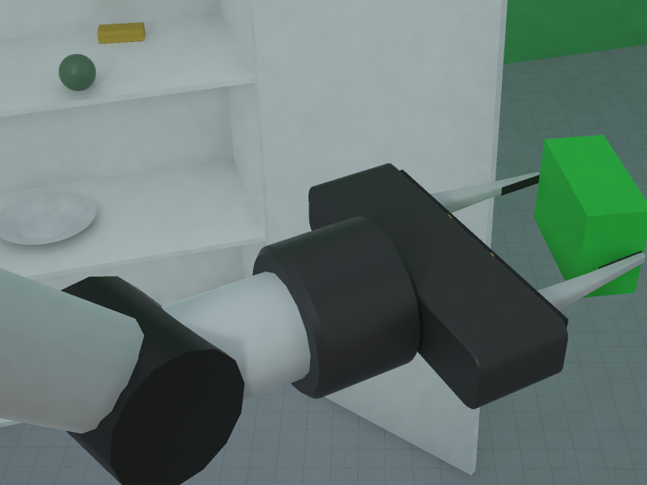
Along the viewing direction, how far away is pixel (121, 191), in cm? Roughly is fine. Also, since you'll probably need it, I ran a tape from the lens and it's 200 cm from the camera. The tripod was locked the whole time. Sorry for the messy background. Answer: 200
